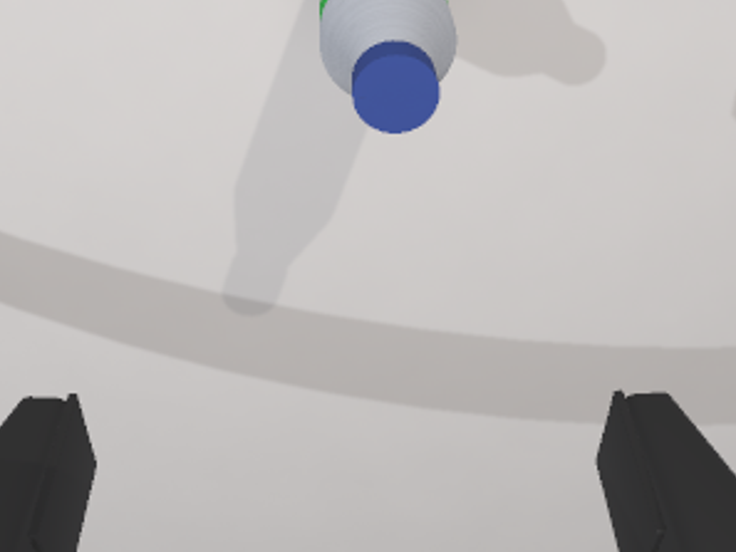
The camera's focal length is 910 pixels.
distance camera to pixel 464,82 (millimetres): 466
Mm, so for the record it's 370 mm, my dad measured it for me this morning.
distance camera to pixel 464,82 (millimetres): 370
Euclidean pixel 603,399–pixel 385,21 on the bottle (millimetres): 303
